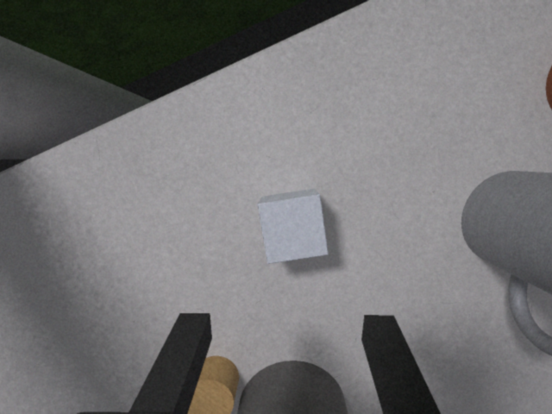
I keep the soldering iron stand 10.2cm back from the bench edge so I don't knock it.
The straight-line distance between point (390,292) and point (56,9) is 69.9cm.
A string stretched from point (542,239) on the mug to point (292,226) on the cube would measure 12.3cm.
